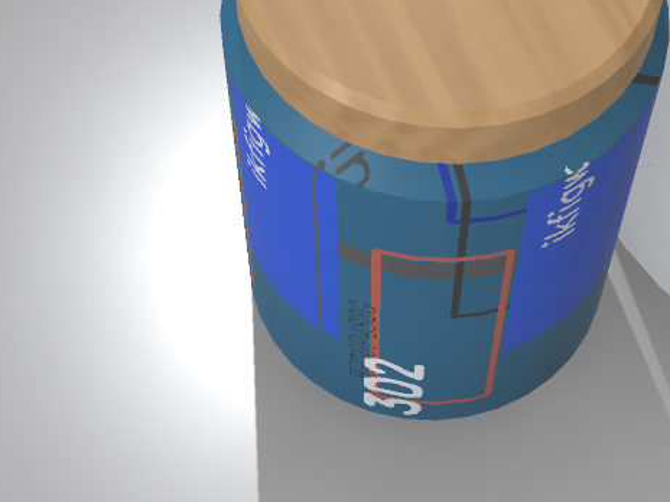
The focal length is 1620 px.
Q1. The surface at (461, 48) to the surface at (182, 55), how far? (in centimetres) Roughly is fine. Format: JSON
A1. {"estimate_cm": 16}

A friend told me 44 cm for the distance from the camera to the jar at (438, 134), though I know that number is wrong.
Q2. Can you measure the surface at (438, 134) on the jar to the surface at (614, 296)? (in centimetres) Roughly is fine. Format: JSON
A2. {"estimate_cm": 13}

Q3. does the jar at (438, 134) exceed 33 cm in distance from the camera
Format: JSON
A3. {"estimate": false}

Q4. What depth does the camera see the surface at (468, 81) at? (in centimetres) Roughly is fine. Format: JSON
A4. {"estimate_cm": 27}

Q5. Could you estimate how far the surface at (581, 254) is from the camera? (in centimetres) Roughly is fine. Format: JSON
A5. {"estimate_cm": 32}

